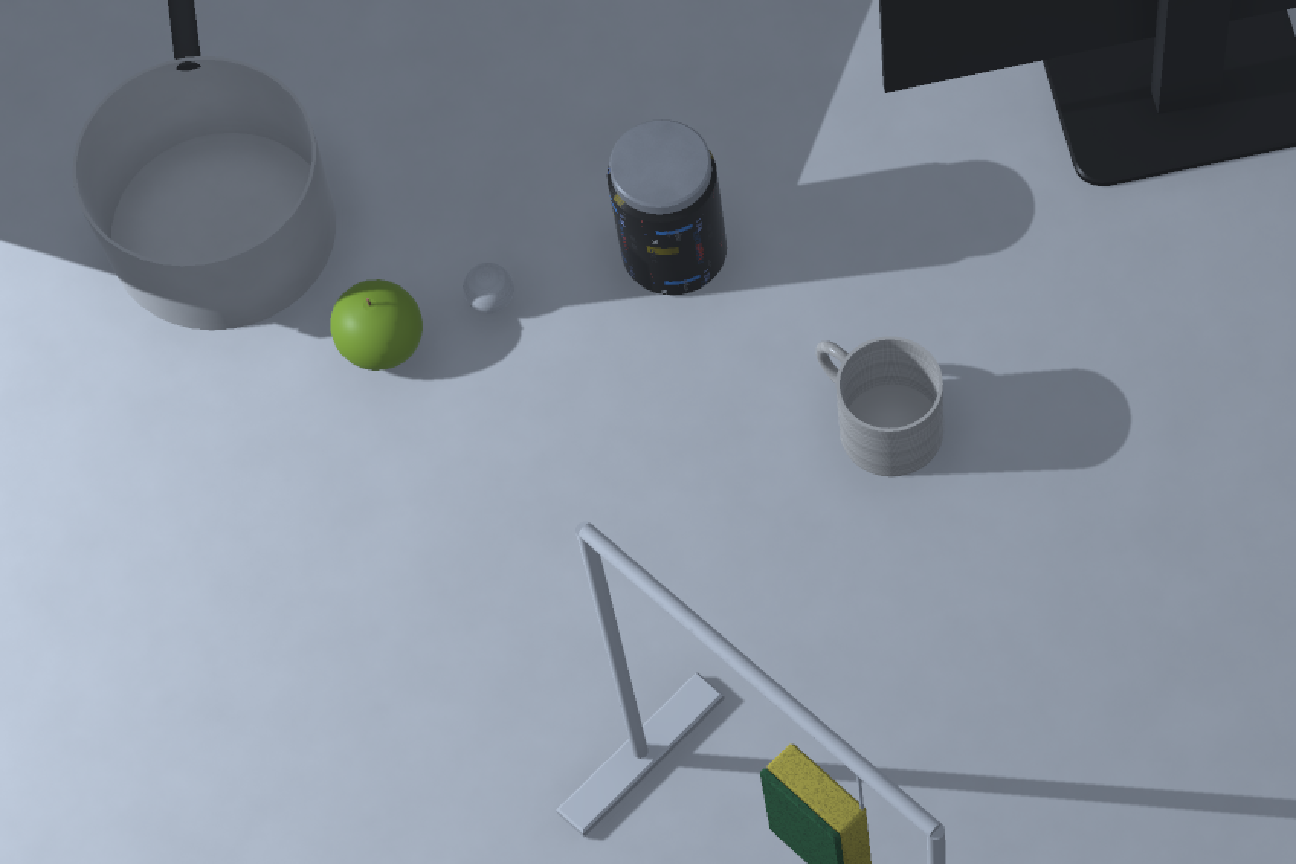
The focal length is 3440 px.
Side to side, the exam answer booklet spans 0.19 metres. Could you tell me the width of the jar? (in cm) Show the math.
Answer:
Distance from the camera: about 279.9 cm
Edge pixels: (614, 217), (719, 197)
Span in pixels = sqrt((719 - 614)^2 + (217 - 197)^2) = 107 px
Actual span = distance from the camera * span in pixels / focal length = 279.9 * 107 / 3440 = 8.7 cm
